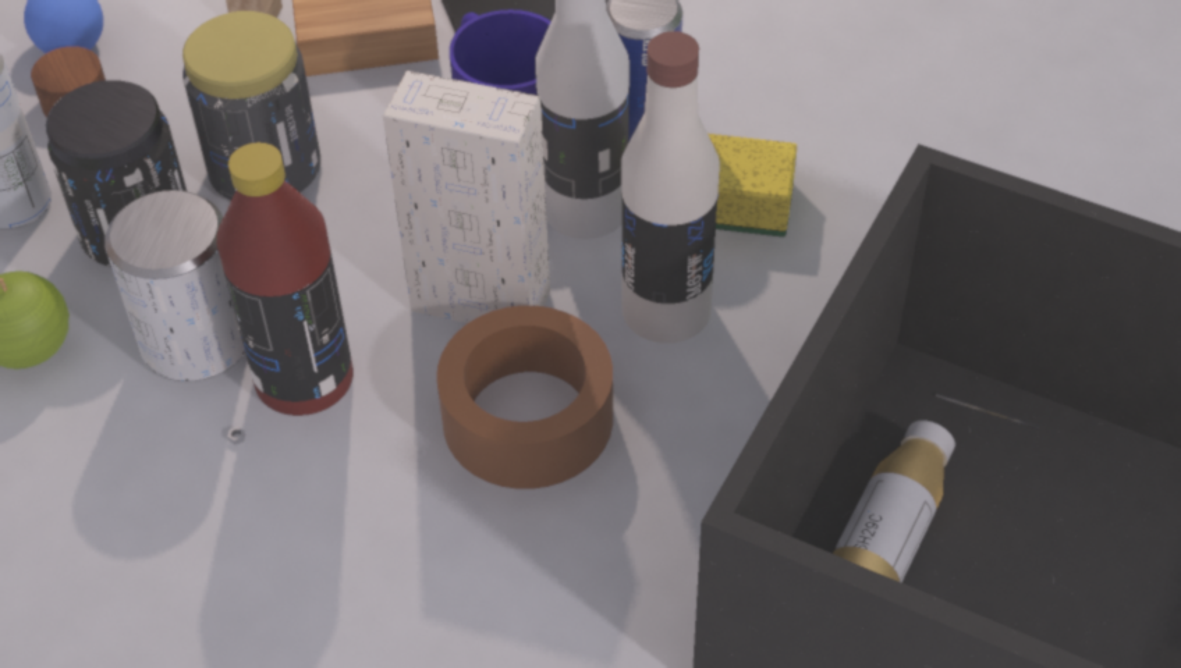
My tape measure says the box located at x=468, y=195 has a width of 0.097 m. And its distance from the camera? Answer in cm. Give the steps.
Physical size ≈ 9.7 cm, as given
Edges: (394, 199), (543, 191)
Size in pixels = √((543 - 394)² + (199 - 191)²) = 149 px
Focal length ≈ 1780 px
Depth = focal length × physical size / size in pixels = 1780 × 9.7 / 149 = 115.9 cm
